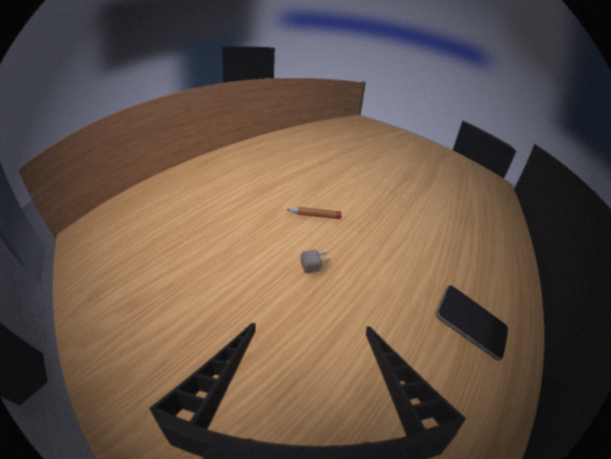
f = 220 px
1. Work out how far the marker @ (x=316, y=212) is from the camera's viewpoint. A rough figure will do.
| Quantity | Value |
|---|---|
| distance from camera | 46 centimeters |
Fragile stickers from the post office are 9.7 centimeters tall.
46 centimeters
